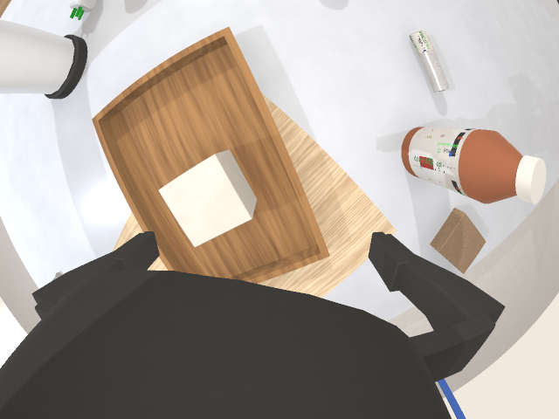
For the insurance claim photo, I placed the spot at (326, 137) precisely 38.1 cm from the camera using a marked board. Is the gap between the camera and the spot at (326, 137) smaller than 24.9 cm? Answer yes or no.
No
